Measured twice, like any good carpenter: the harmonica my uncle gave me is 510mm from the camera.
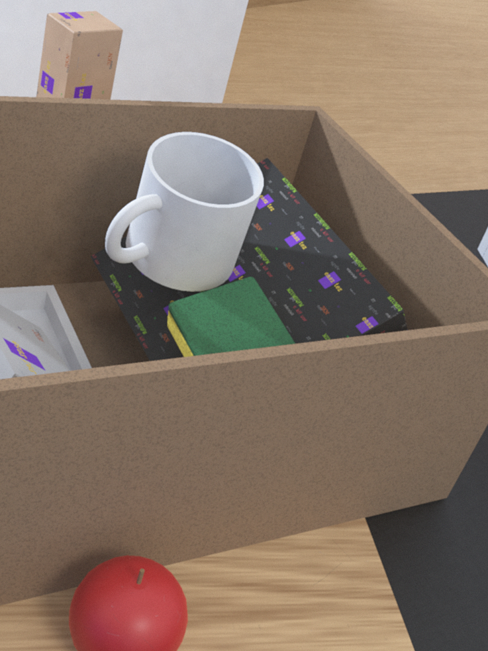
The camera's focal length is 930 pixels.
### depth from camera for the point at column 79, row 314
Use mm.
In camera coordinates, the point at column 79, row 314 has a depth of 760mm.

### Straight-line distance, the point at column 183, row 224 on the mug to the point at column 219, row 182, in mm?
The 3D distance between the point at column 183, row 224 on the mug and the point at column 219, row 182 comes to 78mm.

